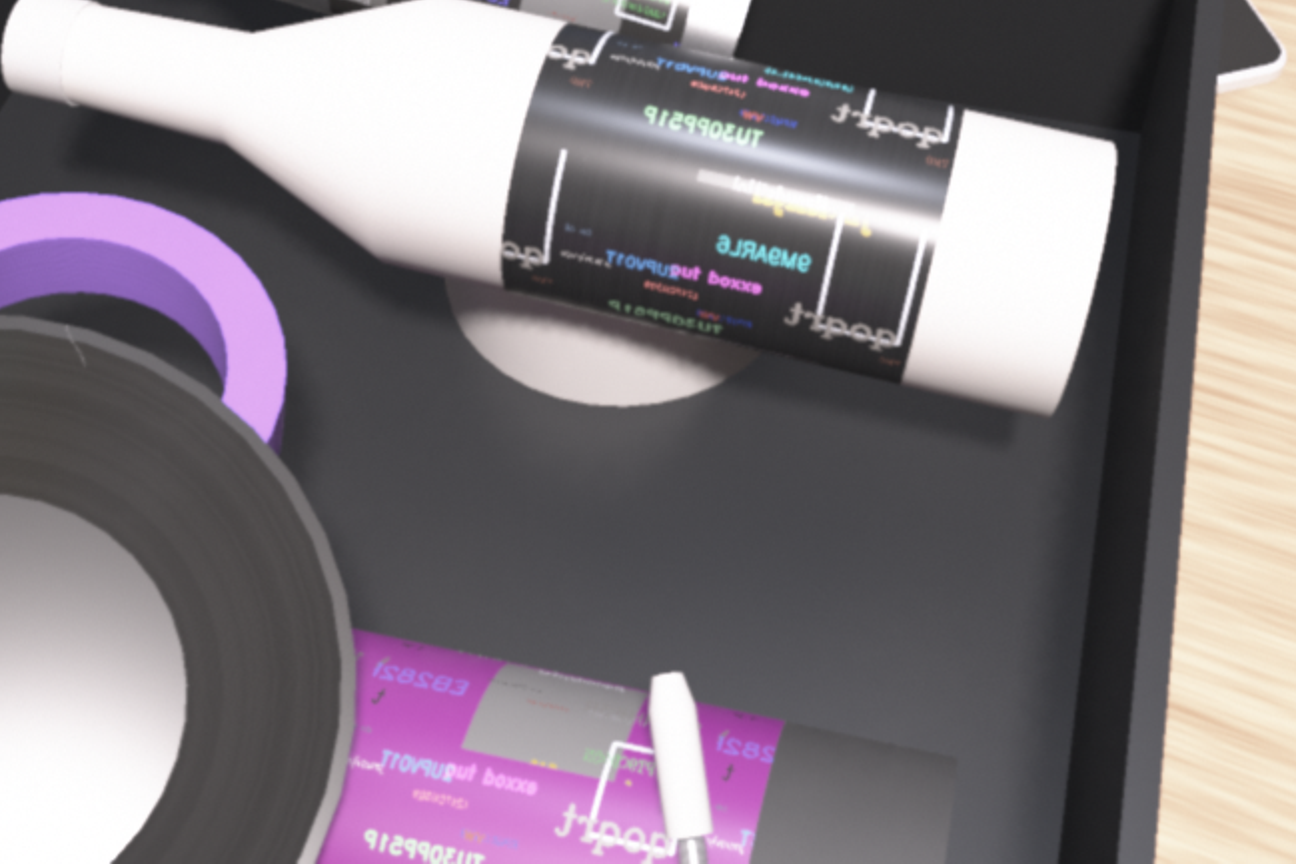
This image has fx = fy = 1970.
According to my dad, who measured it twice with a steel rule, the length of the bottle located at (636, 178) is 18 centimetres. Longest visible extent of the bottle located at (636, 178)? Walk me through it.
Physical size ≈ 18.0 cm (given)
So the length is 18.0 cm.
